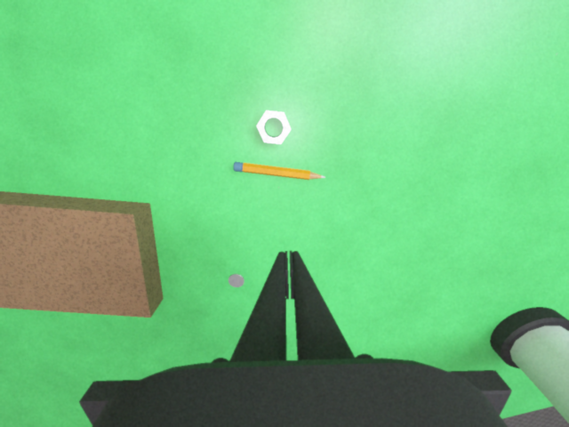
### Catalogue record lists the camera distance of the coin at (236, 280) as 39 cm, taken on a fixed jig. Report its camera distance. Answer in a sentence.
The coin at (236, 280) sits 39 cm from the camera.

